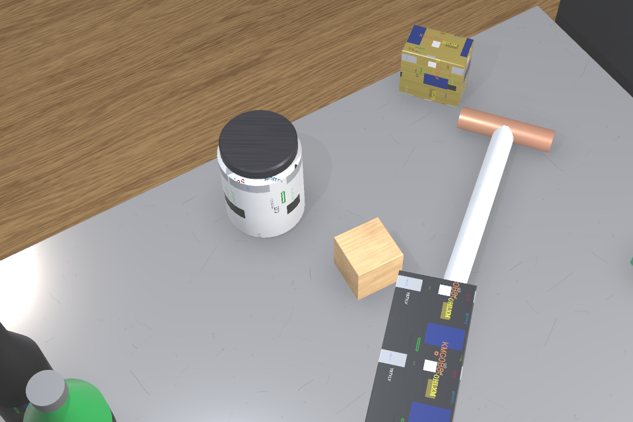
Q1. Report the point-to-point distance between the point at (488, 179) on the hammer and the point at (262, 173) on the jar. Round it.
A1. roughly 27 cm

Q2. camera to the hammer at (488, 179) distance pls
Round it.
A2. roughly 105 cm

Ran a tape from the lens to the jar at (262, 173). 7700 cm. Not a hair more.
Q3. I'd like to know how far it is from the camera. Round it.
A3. That 7700 cm doesn't fit this picture. I'd estimate 94 cm.

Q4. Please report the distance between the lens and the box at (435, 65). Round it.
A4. roughly 109 cm

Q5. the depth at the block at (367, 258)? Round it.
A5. roughly 96 cm

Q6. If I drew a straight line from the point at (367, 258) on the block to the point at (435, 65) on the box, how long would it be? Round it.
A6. roughly 27 cm

